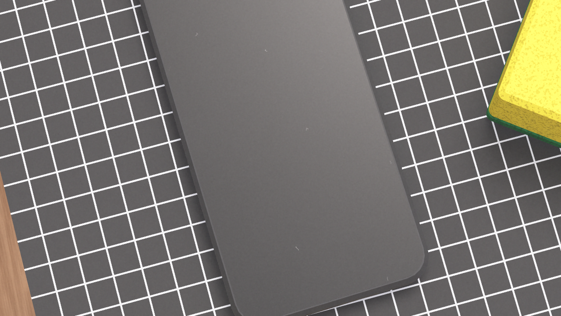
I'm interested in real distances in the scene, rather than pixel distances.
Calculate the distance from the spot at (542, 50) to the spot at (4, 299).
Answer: about 923 millimetres
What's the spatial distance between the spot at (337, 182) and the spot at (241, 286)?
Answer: about 48 millimetres
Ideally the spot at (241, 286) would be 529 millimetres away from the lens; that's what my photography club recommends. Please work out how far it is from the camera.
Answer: about 562 millimetres
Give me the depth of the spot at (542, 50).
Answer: about 549 millimetres
